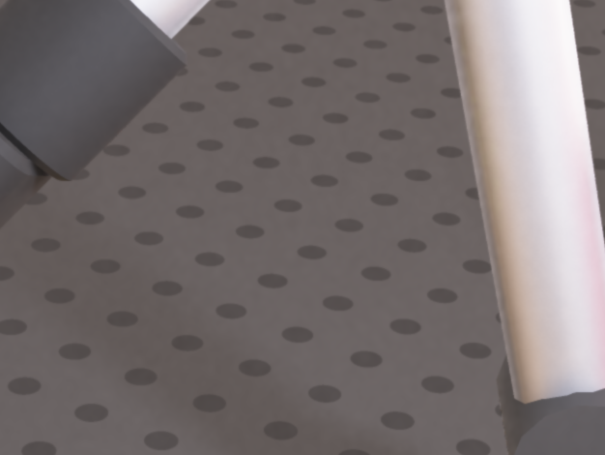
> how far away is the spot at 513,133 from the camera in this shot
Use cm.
Roughly 74.5 cm.
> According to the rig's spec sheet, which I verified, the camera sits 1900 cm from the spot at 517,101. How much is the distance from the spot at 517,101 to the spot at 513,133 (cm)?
~1.3 cm
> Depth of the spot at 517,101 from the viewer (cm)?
It looks closer to 73.8 cm, so I'd double-check that 1900 cm.
